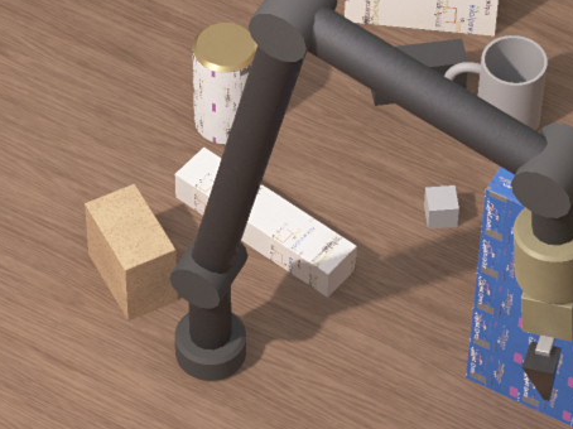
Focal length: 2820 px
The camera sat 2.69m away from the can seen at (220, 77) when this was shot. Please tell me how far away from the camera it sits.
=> 2.69m
